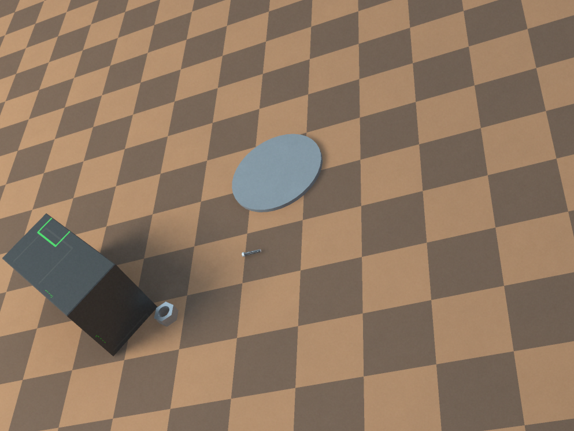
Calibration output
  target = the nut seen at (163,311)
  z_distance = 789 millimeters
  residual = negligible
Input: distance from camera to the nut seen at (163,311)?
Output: 789 millimeters
